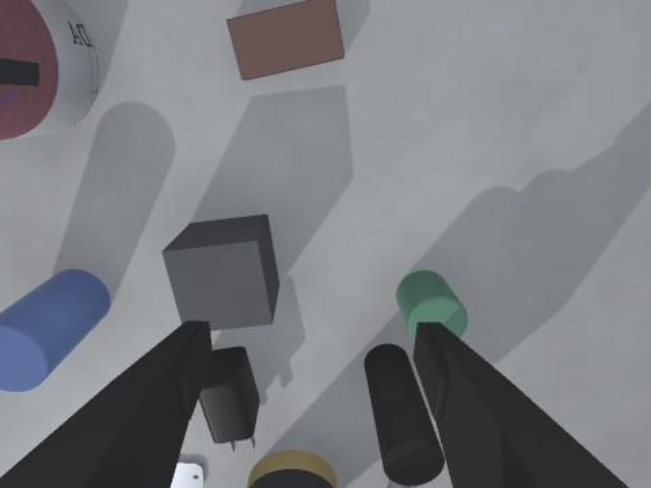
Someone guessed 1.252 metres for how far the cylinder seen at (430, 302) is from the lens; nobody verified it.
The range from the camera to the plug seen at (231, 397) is 0.216 metres.
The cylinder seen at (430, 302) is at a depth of 0.2 metres.
